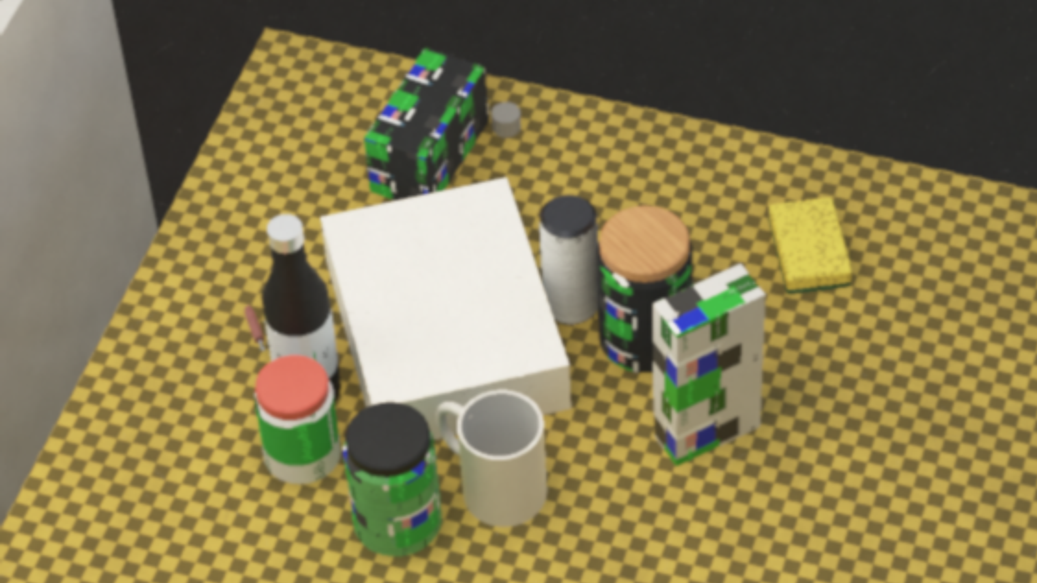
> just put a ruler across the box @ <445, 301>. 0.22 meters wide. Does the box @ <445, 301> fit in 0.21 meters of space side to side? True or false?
False
